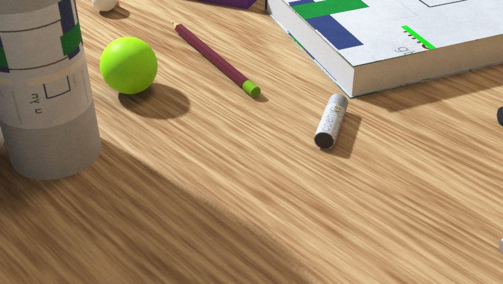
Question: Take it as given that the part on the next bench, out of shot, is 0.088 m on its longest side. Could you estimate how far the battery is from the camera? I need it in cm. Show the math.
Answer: Physical size ≈ 1.4 cm
Endpoints: (322, 117), (340, 124)
Size in the image = √((340 - 322)² + (124 - 117)²) = 19 px
Focal length ≈ 650 px
Distance = focal length · physical size / size in the image = 650 · 1.4 / 19 = 47.9 cm
